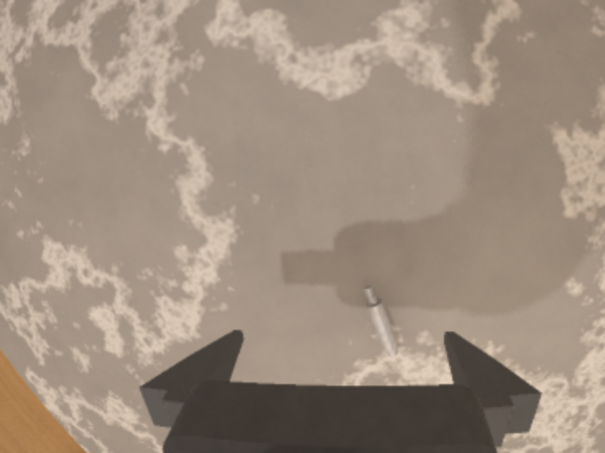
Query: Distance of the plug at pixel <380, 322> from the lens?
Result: Depth: 22 cm.
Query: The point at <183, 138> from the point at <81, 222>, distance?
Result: Approximately 10 cm.
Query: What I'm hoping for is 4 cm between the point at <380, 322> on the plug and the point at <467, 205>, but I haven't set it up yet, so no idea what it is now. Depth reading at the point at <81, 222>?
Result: 25 cm from the camera.
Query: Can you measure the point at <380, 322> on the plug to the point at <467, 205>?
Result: 8 cm or so.
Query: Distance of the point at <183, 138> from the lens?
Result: Close to 22 cm.
